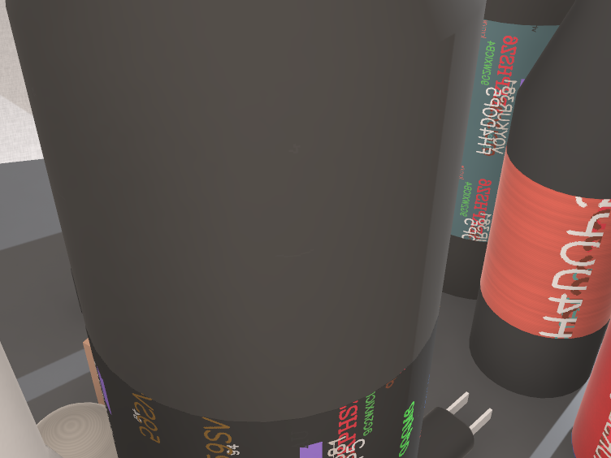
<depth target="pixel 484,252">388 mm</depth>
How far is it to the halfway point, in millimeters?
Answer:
That comes to 194 mm.
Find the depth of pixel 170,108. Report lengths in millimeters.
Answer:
The distance between the lens and pixel 170,108 is 112 mm.
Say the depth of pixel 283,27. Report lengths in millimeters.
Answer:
Pixel 283,27 is at a depth of 107 mm.
